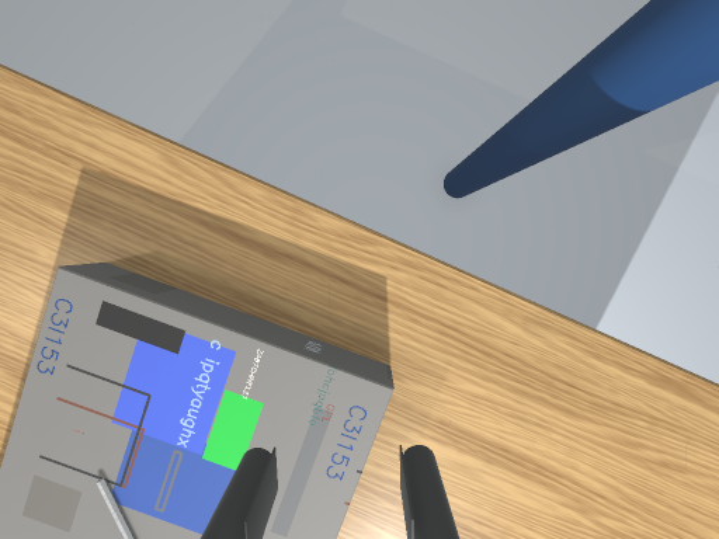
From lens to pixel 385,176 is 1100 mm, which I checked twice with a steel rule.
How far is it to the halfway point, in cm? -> That would be 55 centimeters.
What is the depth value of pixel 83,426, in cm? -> That's 19.6 centimeters.
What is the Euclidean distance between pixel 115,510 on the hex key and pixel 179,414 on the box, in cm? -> 6.4 centimeters
